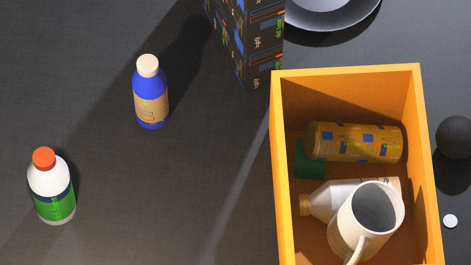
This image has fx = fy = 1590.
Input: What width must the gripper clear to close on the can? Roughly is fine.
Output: 5 centimetres.
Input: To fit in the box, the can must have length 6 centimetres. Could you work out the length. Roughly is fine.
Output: 14 centimetres.
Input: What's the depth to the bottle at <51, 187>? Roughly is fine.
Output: 212 centimetres.
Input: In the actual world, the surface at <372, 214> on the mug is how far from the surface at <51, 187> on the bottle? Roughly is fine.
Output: 43 centimetres.
